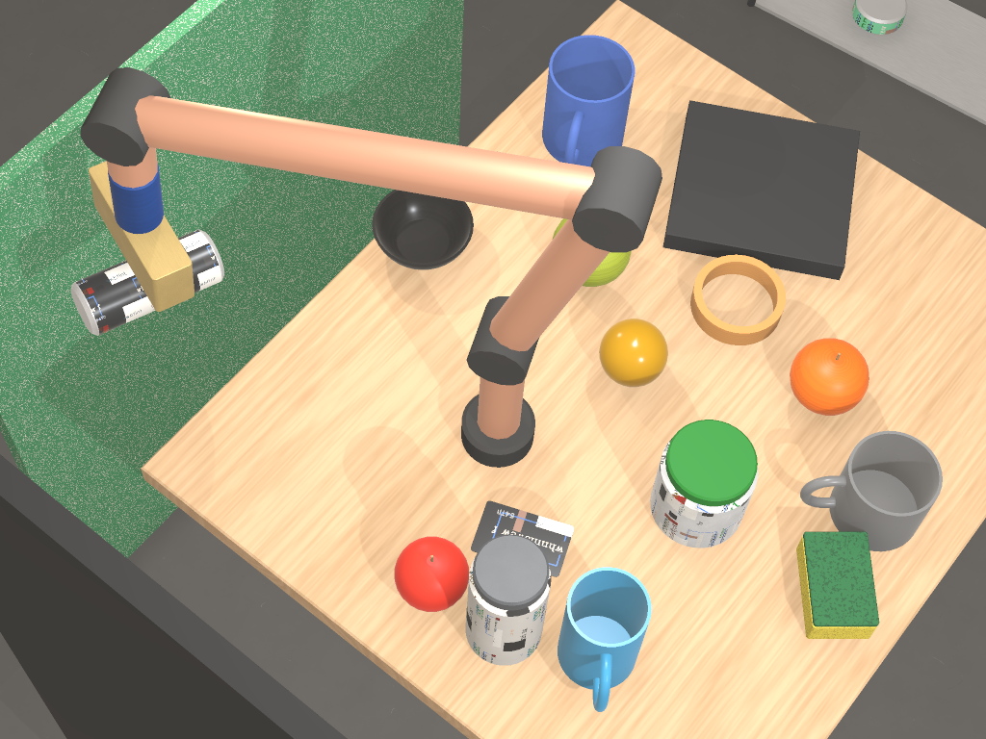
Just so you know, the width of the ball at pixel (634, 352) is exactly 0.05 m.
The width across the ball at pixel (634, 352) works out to 0.05 m.
